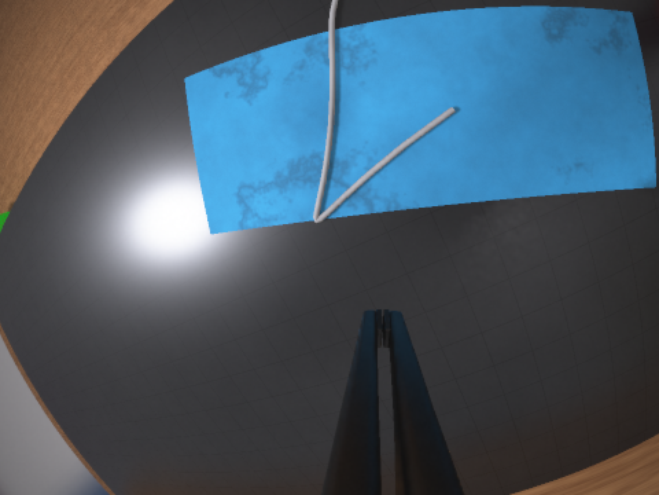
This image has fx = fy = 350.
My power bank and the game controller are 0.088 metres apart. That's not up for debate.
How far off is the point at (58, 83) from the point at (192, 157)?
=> 2.02 metres.
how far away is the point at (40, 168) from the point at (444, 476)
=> 0.777 metres.
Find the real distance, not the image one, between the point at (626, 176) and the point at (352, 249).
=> 0.326 metres.
